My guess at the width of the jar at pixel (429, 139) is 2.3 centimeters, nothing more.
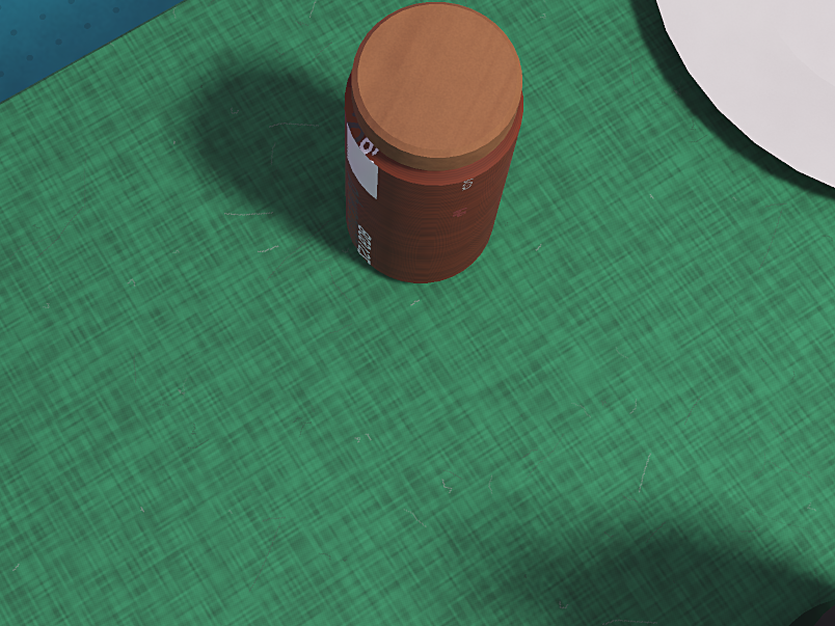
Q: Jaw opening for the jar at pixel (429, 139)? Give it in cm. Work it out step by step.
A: Distance from the camera ≈ 48.9 cm
Opposite edges: (345, 142), (515, 142)
Apparent span = 515 - 345 = 170 px
Focal length ≈ 1440 px
Actual span = distance from the camera · apparent span / focal length = 48.9 · 170 / 1440 = 5.8 cm
